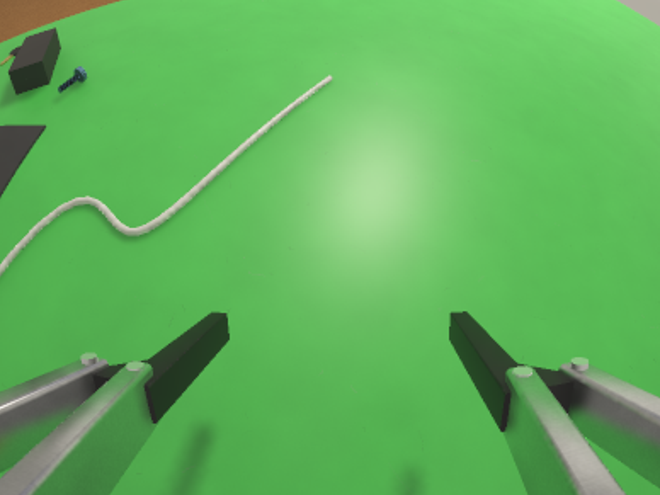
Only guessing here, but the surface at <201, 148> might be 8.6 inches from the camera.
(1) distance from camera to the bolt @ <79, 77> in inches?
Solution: Around 10.8 inches.
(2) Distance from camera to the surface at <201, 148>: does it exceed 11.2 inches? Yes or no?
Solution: no
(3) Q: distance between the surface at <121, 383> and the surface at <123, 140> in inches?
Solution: ~8.5 inches
